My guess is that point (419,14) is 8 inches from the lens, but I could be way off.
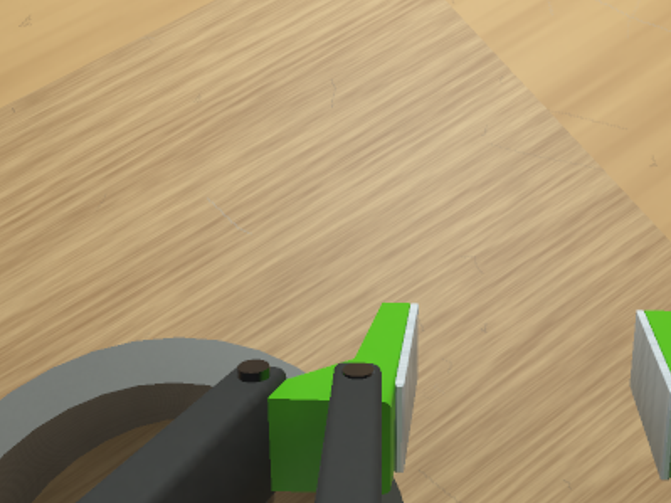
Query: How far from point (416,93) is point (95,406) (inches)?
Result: Measured point to point, point (95,406) and point (416,93) are 4.4 inches apart.
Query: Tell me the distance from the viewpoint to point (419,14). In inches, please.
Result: The distance between the lens and point (419,14) is 10 inches.
